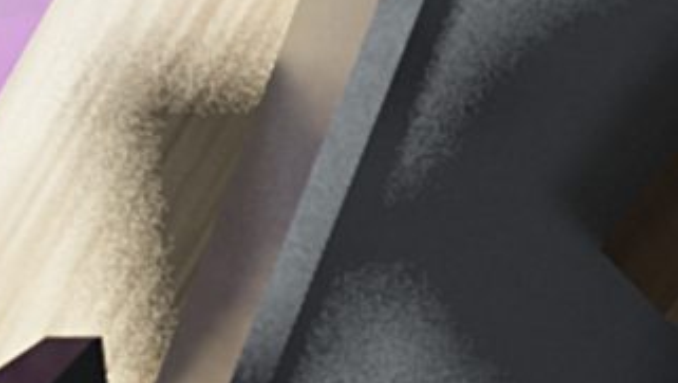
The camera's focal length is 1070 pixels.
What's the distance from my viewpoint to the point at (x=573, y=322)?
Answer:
15.5 cm.
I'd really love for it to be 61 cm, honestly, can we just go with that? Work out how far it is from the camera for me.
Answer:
15.5 cm.
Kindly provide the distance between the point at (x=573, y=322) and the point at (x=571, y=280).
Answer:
0.7 cm.
